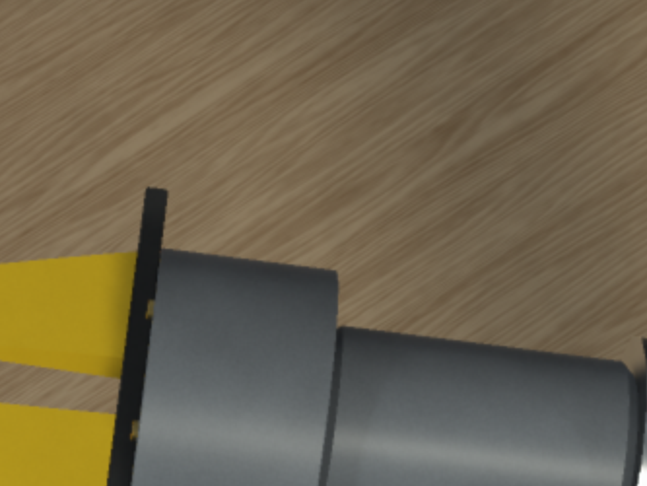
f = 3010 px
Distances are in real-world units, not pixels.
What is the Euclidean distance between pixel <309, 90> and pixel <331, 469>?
Going straight from pixel <309, 90> to pixel <331, 469> covers 105.1 cm.
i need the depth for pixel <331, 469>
Along the camera's viewing axis, pixel <331, 469> is 73.9 cm out.
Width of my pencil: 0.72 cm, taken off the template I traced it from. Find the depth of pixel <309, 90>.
In camera coordinates, pixel <309, 90> has a depth of 178 cm.
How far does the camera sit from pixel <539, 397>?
The depth of pixel <539, 397> is 74.4 cm.
